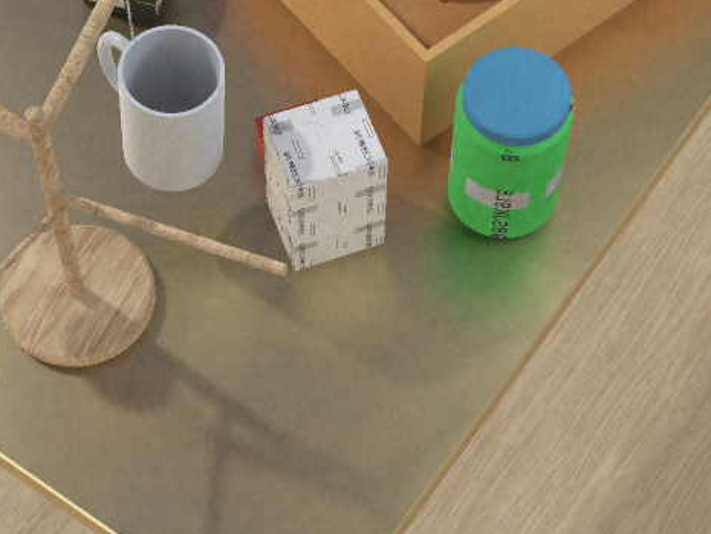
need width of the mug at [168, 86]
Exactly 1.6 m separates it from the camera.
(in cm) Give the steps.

Distance from the camera = 160.0 cm (given)
Edges: (120, 114), (224, 102)
Apparent span = sqrt((224 - 120)**2 + (114 - 102)**2) = 105 px
Focal length ~ 1990 px
Physical span = distance from the camera * apparent span / focal length = 160.0 * 105 / 1990 = 8.4 cm
